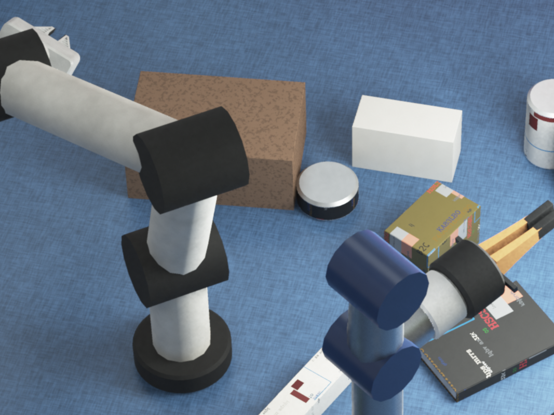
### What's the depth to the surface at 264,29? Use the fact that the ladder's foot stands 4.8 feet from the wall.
Roughly 12.6 feet

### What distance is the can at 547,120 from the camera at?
Roughly 11.6 feet

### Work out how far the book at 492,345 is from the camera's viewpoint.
Roughly 11.1 feet

